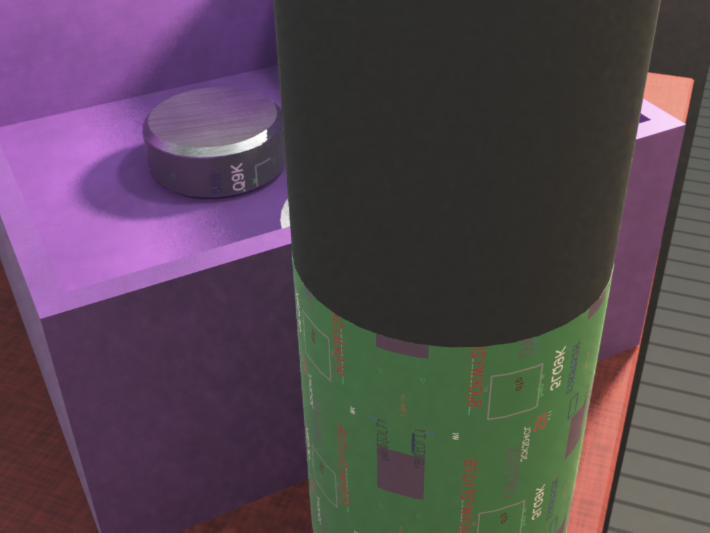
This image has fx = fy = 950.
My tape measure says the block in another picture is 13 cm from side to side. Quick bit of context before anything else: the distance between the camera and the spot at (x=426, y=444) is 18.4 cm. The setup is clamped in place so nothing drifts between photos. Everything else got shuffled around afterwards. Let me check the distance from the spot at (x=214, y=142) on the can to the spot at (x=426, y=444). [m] Straight line: 0.25 m.
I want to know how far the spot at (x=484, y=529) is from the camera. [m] The depth is 0.2 m.
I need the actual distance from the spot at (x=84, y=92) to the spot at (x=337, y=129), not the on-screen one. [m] It comes to 0.367 m.
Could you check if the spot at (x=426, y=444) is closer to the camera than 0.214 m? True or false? true
